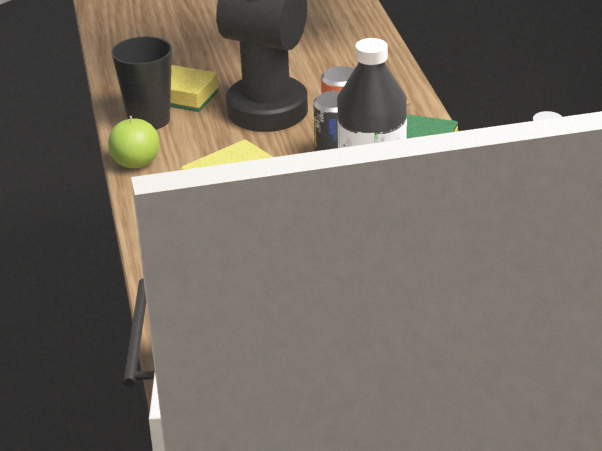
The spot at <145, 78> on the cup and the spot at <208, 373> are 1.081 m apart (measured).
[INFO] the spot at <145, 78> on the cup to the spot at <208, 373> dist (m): 1.081
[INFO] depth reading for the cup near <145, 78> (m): 1.917
